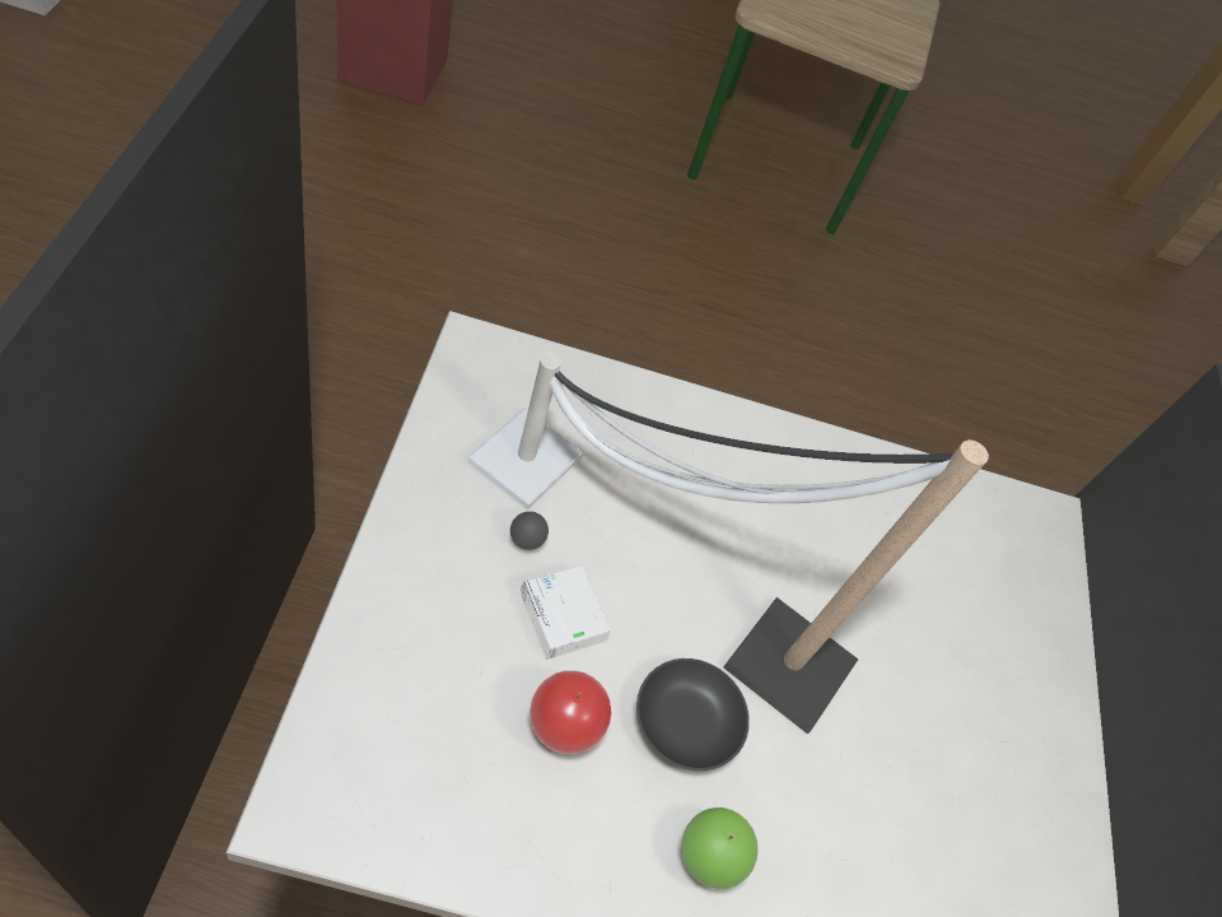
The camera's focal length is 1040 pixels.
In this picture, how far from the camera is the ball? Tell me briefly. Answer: It's 112.5 centimetres away.
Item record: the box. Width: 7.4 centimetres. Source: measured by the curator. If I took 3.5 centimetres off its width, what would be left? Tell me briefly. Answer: It works out to 3.9 centimetres.
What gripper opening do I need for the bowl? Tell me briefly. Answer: 11.9 centimetres wide.
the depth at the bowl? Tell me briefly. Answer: 108 centimetres from the camera.
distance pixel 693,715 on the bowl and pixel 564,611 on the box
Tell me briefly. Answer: 17.1 centimetres
